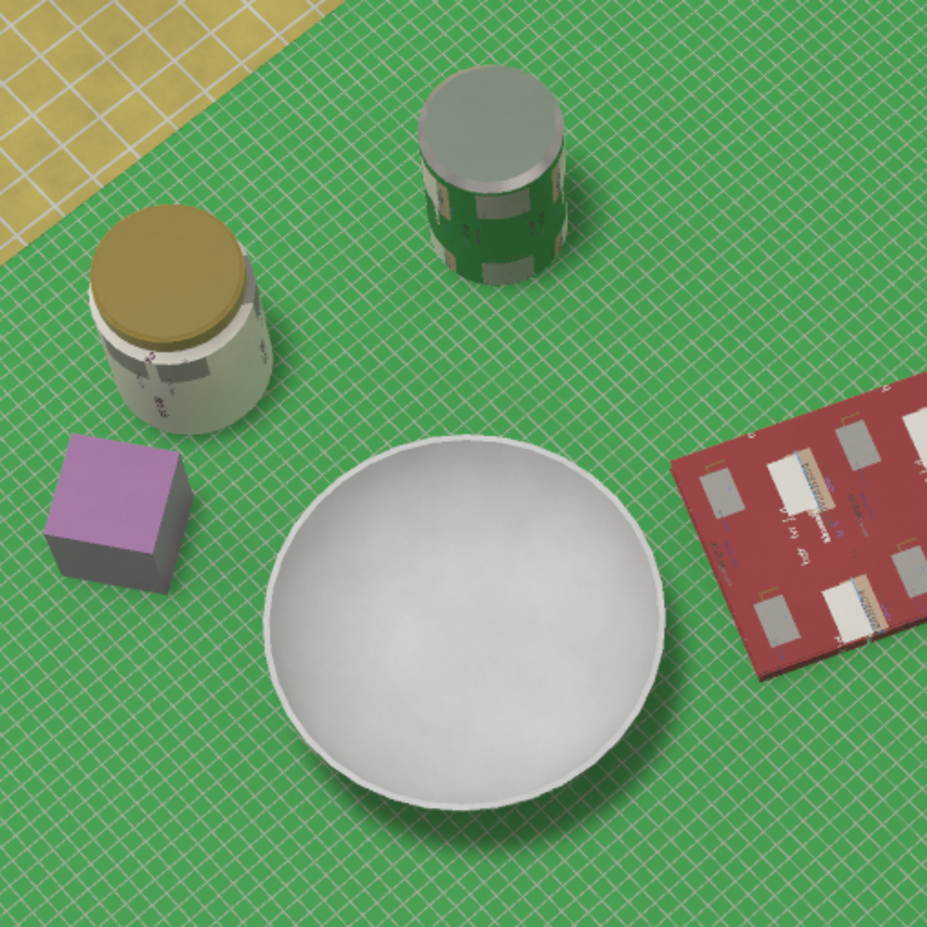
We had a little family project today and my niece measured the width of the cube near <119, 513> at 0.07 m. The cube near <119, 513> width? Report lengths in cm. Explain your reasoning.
Actual span ≈ 7.0 cm (as stated)
So the width is 7.0 cm.
